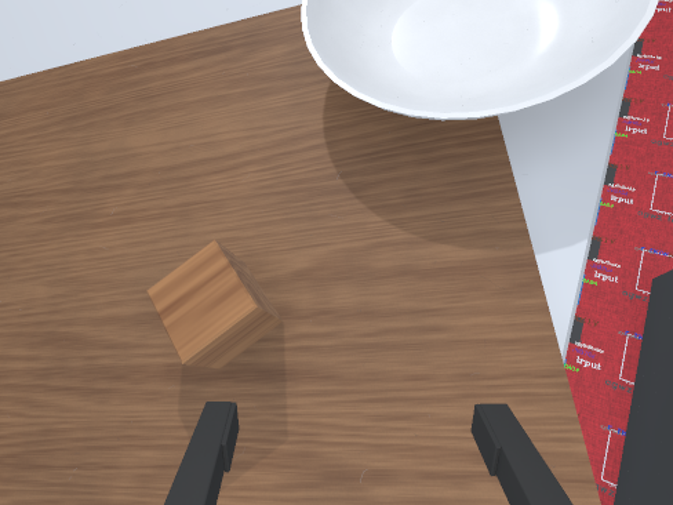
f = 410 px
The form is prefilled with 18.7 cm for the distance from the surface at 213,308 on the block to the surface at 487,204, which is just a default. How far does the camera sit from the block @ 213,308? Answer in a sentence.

The camera is 17.9 cm from the block @ 213,308.

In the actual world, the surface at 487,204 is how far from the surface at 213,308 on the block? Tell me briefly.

roughly 14.7 cm

